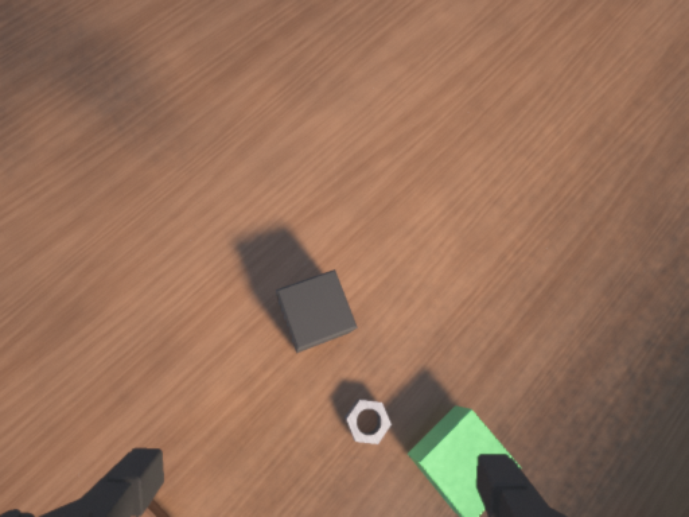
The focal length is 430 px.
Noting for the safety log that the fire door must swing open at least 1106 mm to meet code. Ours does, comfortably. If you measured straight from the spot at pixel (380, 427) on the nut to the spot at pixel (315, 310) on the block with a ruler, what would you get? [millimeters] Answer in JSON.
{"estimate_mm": 90}

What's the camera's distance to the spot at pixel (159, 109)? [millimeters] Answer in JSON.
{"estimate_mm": 335}

